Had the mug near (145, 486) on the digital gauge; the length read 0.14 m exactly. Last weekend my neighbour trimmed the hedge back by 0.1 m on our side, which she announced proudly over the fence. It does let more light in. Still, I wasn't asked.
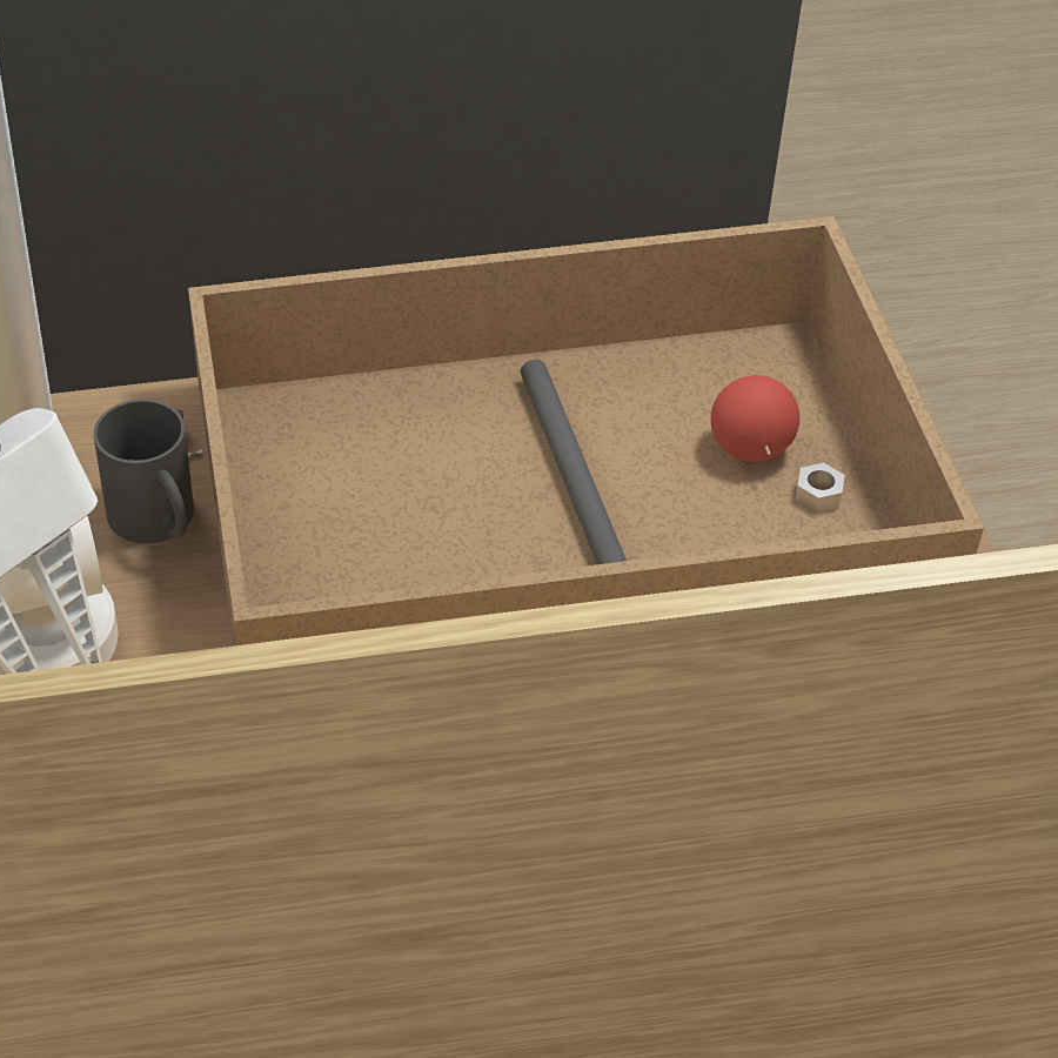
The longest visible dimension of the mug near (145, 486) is 0.14 m.
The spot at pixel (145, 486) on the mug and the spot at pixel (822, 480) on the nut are 0.67 m apart.
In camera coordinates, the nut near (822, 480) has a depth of 2.07 m.
